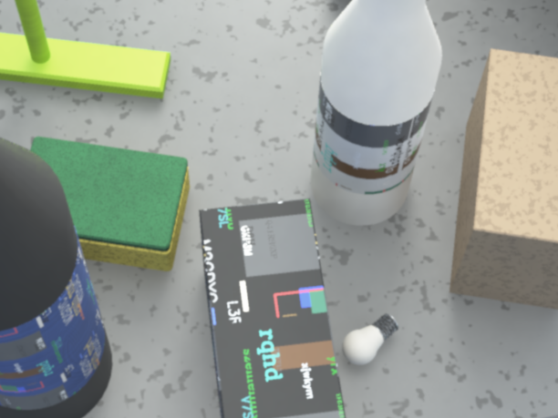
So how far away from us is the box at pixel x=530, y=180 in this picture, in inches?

24.5

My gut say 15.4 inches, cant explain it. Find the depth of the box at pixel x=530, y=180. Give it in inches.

24.5

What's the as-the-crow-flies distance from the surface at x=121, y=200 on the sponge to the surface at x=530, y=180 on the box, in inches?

9

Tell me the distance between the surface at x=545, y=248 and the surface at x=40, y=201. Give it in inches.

10.8

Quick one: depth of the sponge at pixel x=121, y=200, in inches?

26.3

